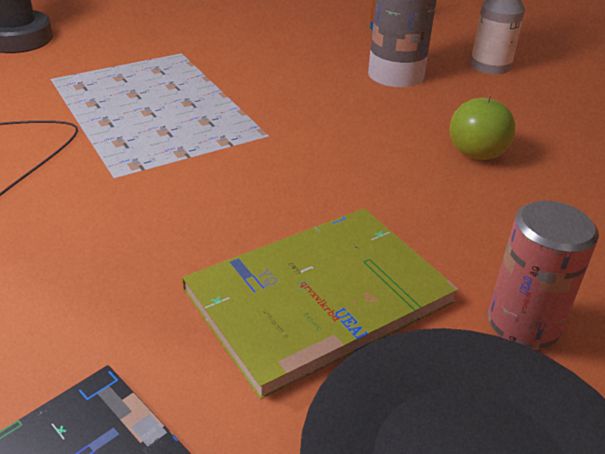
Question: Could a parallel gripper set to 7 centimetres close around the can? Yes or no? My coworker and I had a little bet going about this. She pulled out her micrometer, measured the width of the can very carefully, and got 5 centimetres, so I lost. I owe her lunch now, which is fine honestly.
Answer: Yes

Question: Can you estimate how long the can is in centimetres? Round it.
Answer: It's 10 centimetres long.

